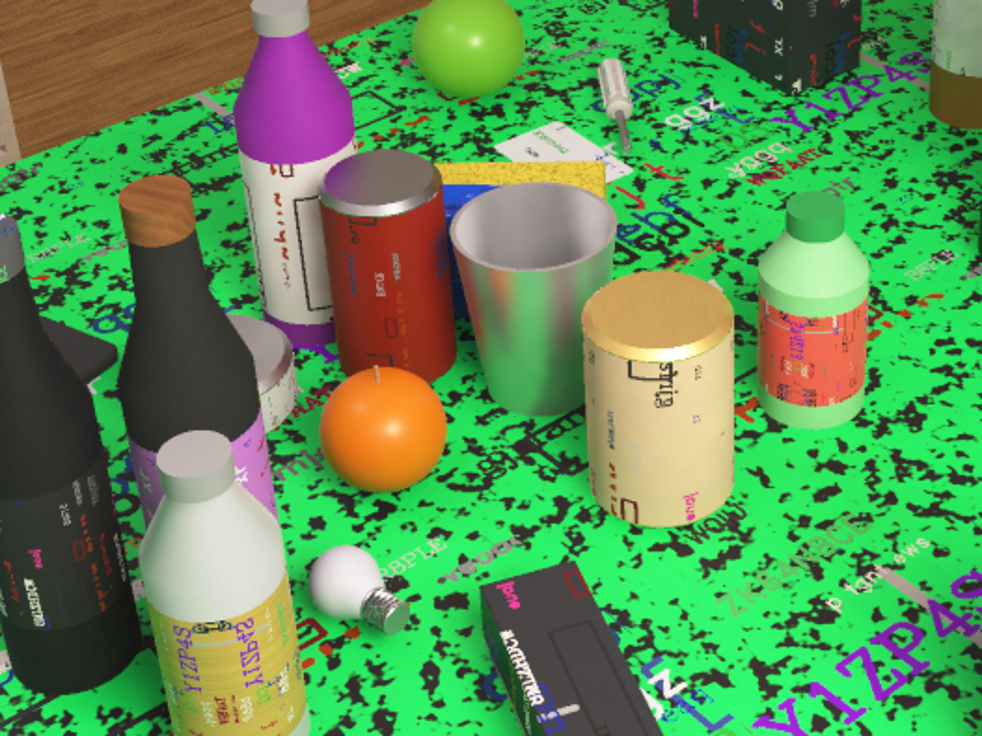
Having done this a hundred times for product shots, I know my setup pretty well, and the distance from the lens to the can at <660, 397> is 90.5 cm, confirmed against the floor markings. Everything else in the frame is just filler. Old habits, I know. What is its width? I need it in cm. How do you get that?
Depth ~ 90.5 cm (given)
Opposite edges: (586, 399), (733, 399)
Size in pixels = 733 - 586 = 147 px
Focal length ~ 1940 px
Actual size = depth * size in pixels / focal length = 90.5 * 147 / 1940 = 6.9 cm
